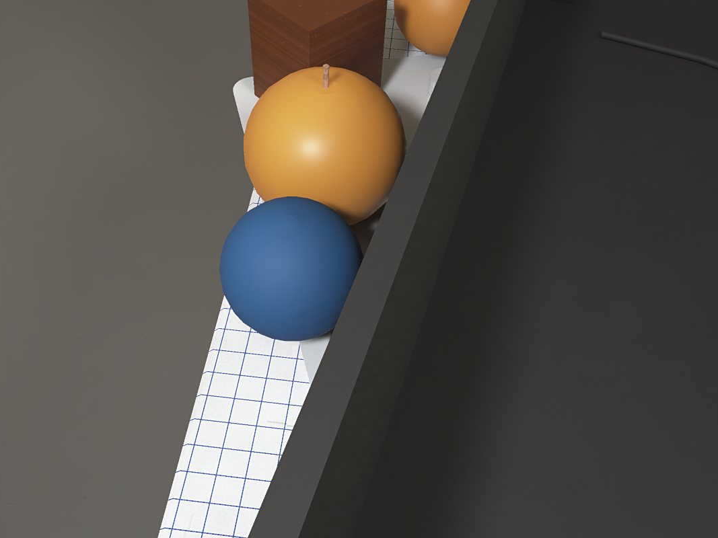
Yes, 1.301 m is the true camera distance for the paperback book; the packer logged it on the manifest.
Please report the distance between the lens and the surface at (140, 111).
~1.684 m
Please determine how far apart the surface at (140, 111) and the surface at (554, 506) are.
~1.575 m
